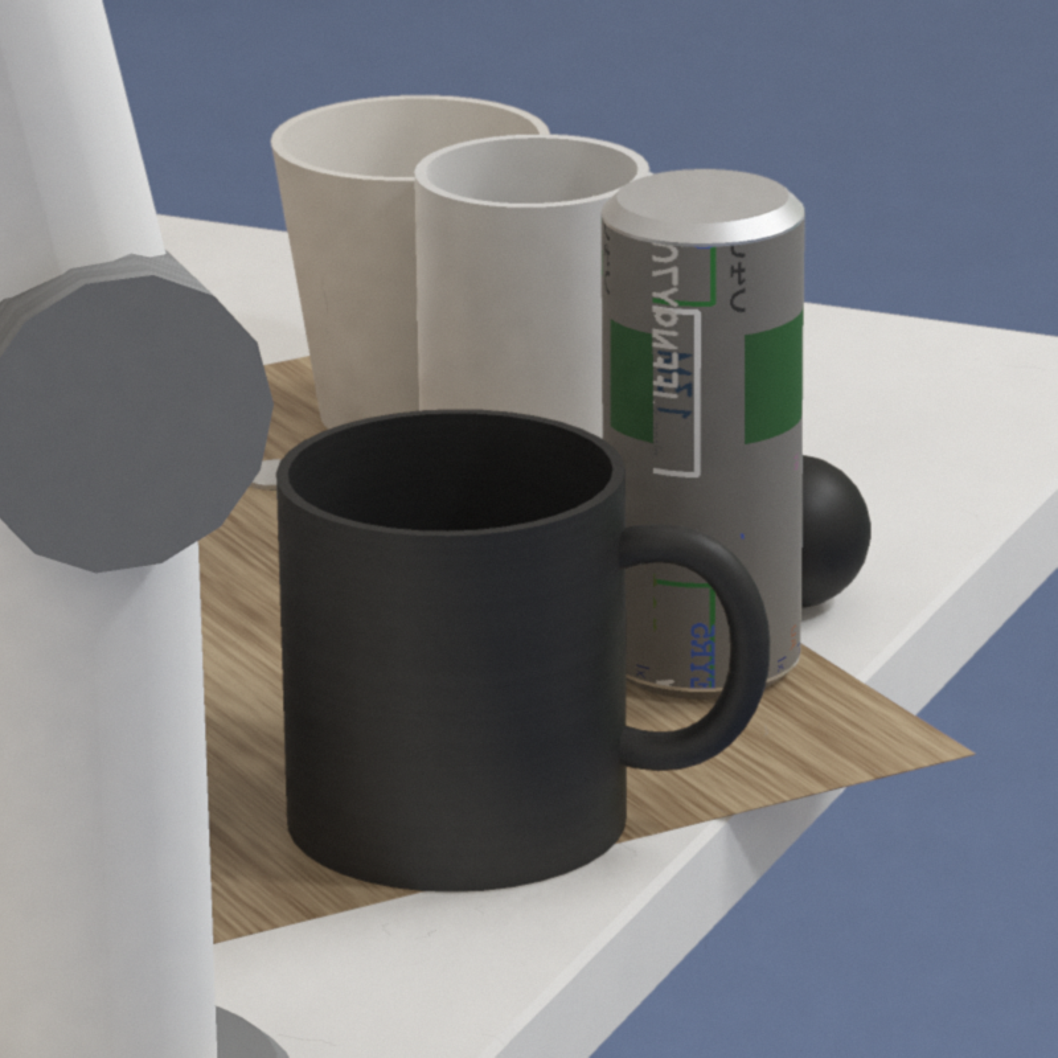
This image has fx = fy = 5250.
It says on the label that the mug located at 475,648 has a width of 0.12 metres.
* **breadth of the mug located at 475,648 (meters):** 0.12
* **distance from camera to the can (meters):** 1.36
